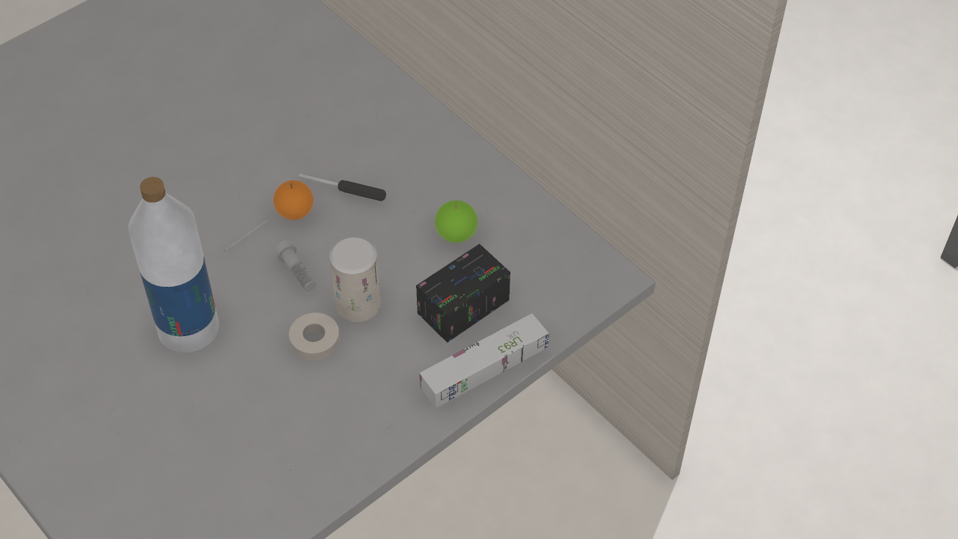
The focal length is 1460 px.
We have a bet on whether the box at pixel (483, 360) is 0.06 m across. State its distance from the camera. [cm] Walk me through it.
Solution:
Physical size ~ 5.3 cm
Edges: (475, 343), (493, 376)
Size in pixels = sqrt((493 - 475)**2 + (376 - 343)**2) = 38 px
Distance from the camera = focal length * physical size / size in pixels = 1460 * 5.3 / 38 = 203.6 cm
